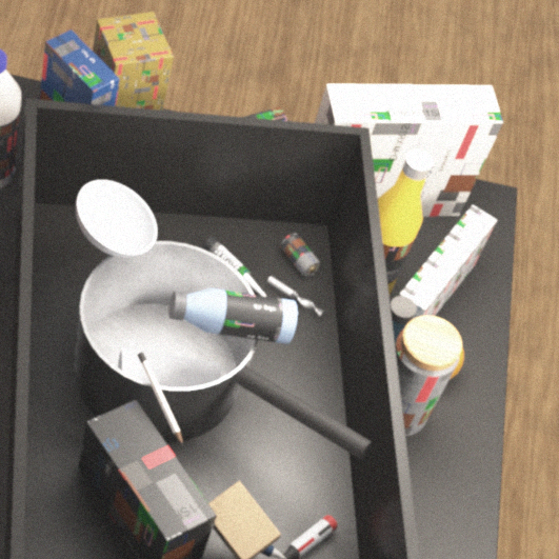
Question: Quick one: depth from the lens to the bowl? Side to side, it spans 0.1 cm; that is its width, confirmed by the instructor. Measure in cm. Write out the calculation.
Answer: 0.1 cm can't be right, so I'll go by the picture.
Real size: about 9.8 cm
Edges: (83, 187), (145, 249)
Size in pixels = sqrt((145 - 83)^2 + (249 - 187)^2) = 88 px
Focal length: about 1550 px
Distance = focal length * real size / size in pixels = 1550 * 9.8 / 88 = 172.6 cm
